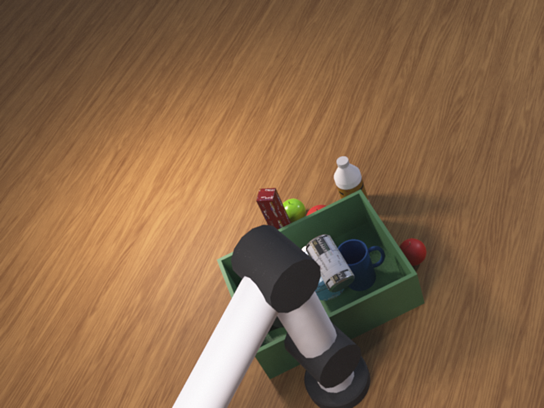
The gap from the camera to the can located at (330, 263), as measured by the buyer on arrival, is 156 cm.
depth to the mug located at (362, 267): 162 cm
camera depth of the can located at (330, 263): 156 cm
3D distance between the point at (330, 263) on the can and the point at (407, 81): 81 cm
